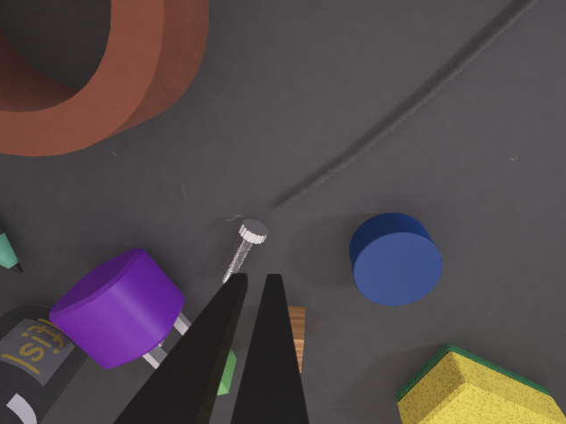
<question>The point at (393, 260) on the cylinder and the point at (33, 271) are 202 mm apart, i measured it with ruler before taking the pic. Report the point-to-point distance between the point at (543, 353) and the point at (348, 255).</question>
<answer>152 mm</answer>
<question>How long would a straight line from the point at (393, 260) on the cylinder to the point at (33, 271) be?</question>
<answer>202 mm</answer>
